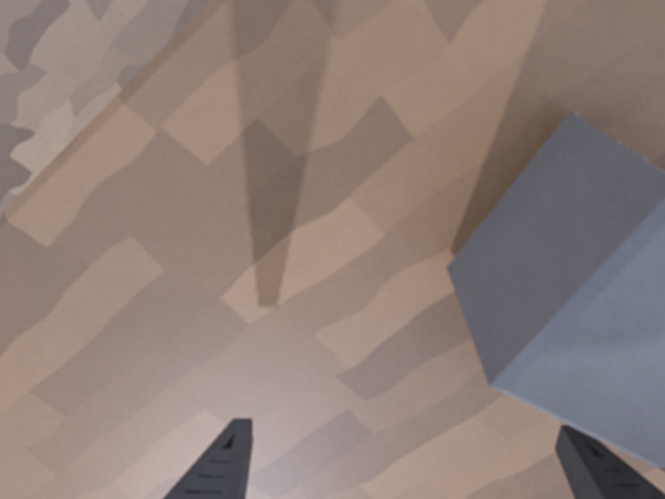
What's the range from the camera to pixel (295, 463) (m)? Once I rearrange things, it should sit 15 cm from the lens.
Roughly 0.135m.
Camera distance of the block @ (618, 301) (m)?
Roughly 0.071m from the viewpoint.
